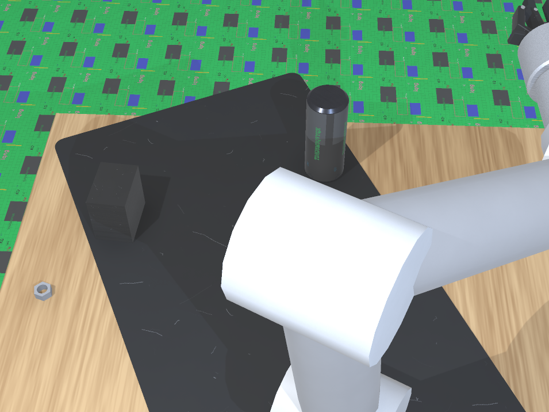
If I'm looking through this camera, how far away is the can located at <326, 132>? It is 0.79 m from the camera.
0.79 m
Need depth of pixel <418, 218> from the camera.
0.42 m
